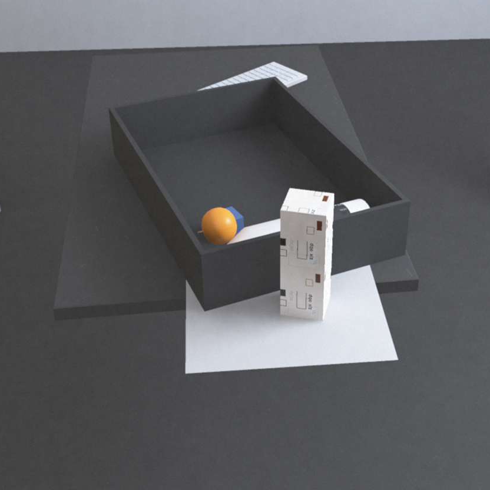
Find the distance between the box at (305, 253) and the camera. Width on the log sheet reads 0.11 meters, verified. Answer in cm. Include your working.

Actual size ≈ 11.0 cm (your figure)
Opposite edges: (280, 253), (331, 255)
Size in the image = √((331 − 280)² + (255 − 253)²) = 51 px
Focal length ≈ 840 px
Depth = focal length × actual size ÷ size in the image = 840 × 11.0 ÷ 51 = 181.2 cm
